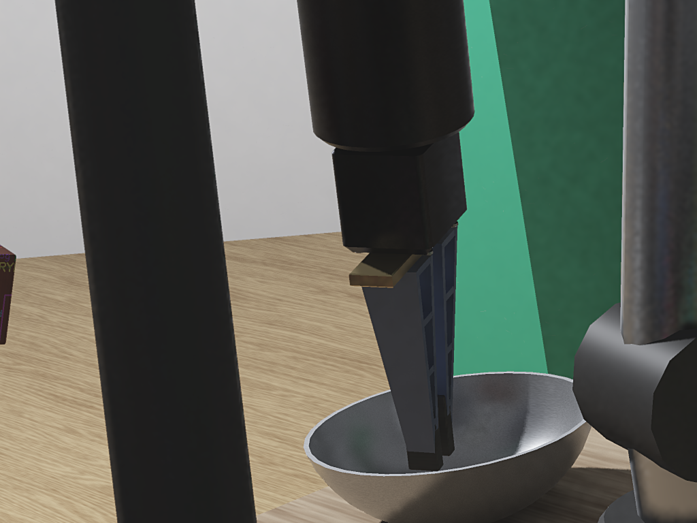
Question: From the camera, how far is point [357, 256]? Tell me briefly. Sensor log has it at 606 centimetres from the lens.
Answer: The scene depth at point [357, 256] is 606 centimetres.

